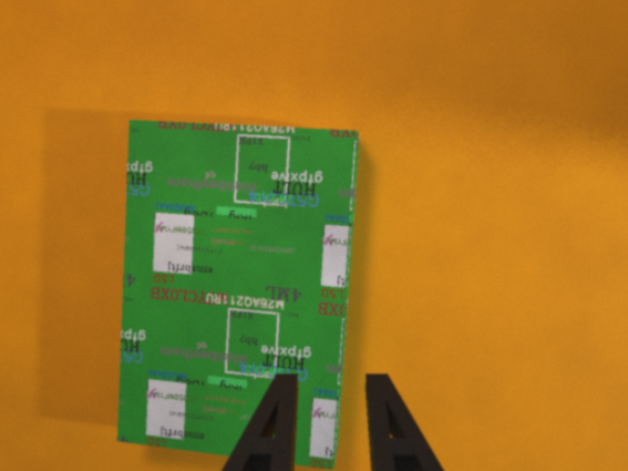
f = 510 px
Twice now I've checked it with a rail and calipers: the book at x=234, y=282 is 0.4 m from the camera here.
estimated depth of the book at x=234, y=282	0.4 m
